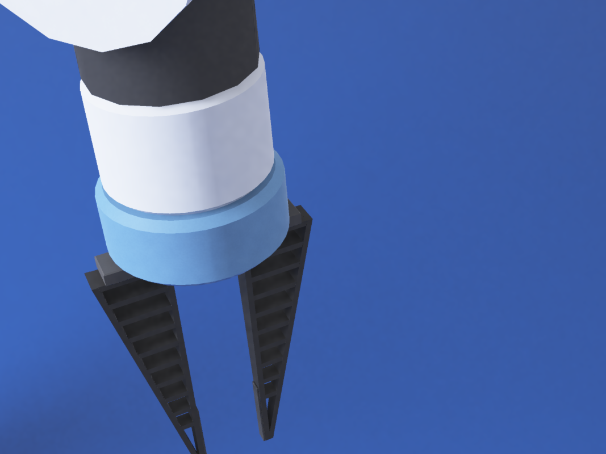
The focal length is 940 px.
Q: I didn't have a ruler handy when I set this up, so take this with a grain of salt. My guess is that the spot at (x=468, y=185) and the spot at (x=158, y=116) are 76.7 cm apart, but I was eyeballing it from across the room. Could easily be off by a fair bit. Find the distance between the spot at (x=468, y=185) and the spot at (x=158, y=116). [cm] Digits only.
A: 84.1
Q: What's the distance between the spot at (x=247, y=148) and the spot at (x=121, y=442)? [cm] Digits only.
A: 52.9
